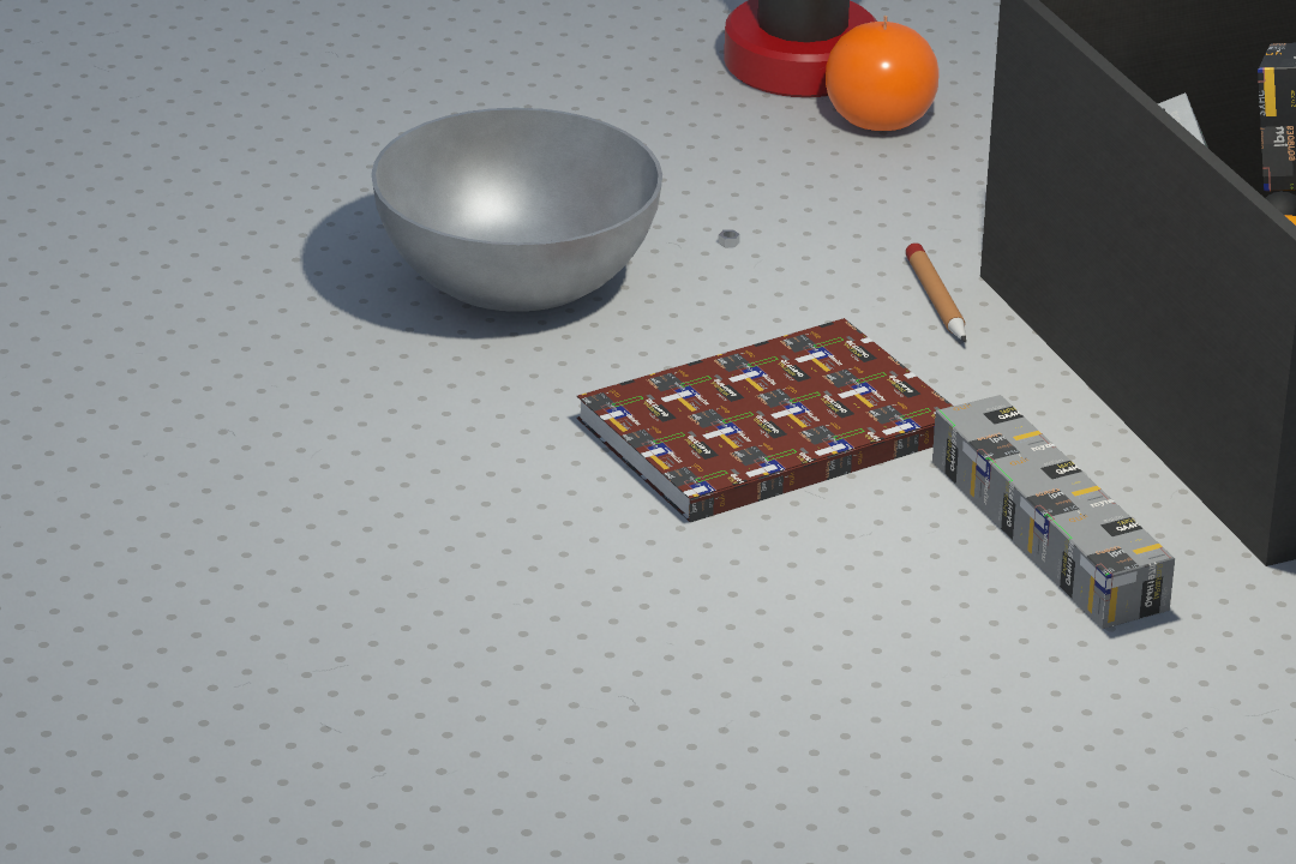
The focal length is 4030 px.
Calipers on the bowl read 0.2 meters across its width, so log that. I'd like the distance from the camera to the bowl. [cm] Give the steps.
Physical span = 20.0 cm, as given
Endpoints: (377, 210), (657, 210)
Apparent span = 657 - 377 = 280 px
Distance = focal length * physical span / apparent span = 4030 * 20.0 / 280 = 287.9 cm
